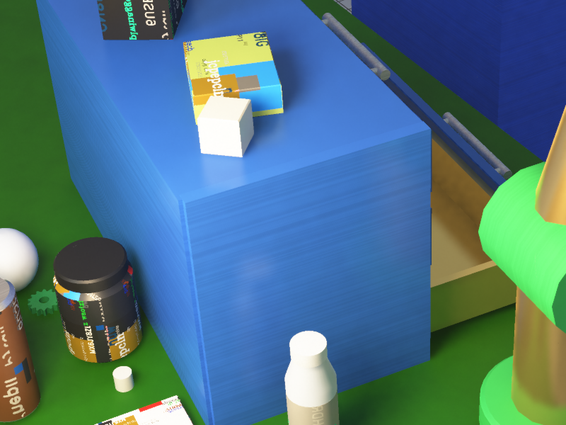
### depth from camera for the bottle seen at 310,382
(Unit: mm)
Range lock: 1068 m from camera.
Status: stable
I think there's been a mix-up: it looks like 1068 millimetres, not 1068 m.

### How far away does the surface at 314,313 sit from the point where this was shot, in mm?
1128 millimetres.

